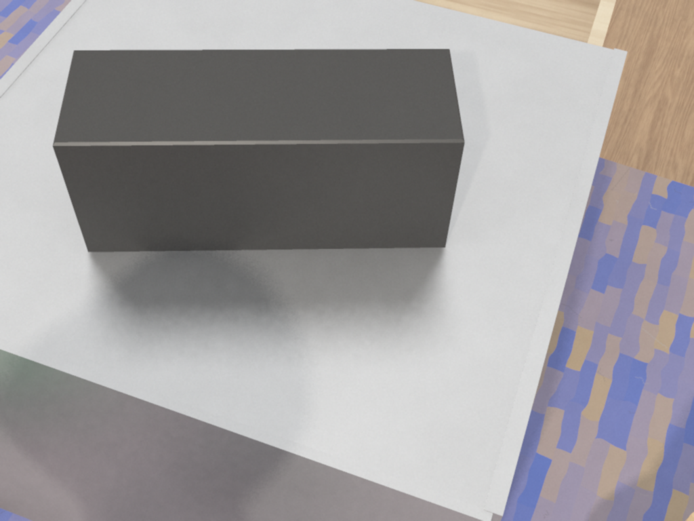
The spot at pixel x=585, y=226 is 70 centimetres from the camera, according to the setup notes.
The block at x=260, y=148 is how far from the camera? The depth is 33.6 centimetres.
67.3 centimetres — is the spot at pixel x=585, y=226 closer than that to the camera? No.
